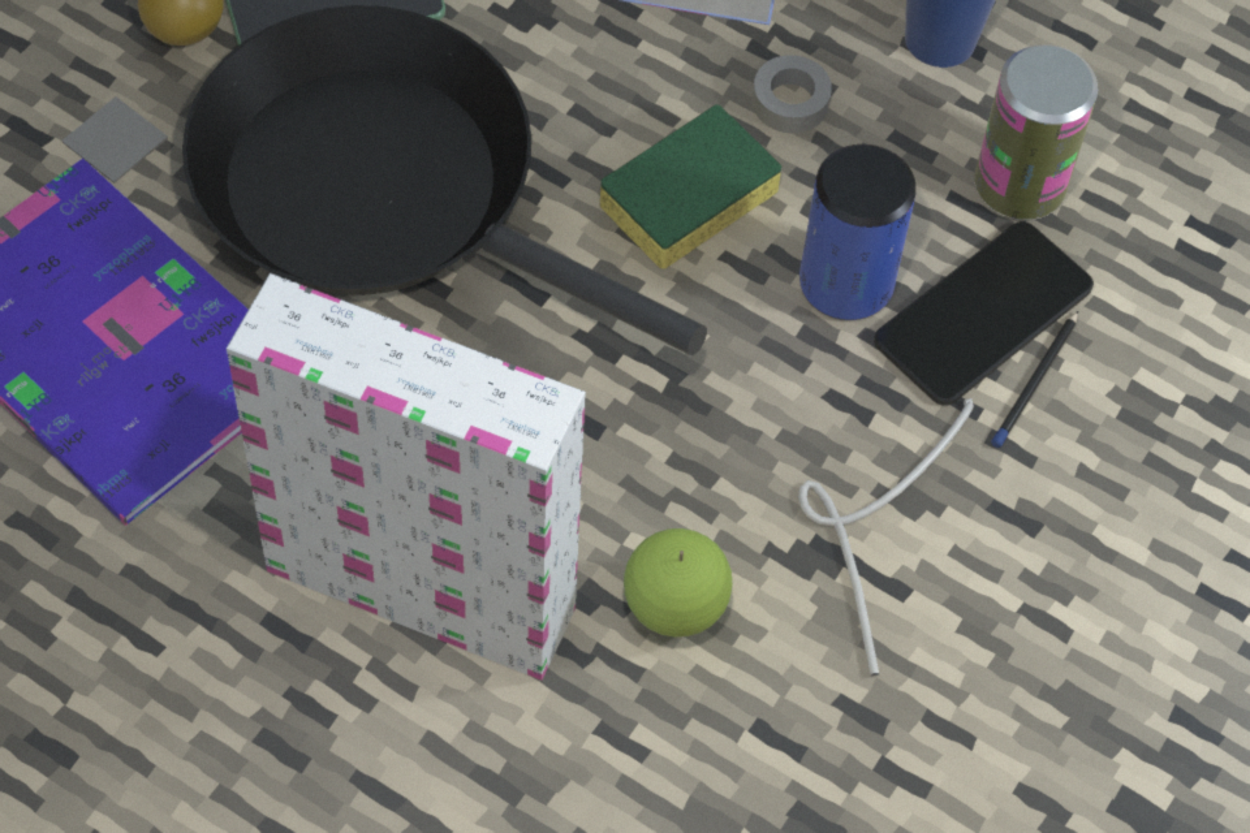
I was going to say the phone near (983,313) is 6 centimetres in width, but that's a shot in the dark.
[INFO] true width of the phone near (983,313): 7 centimetres
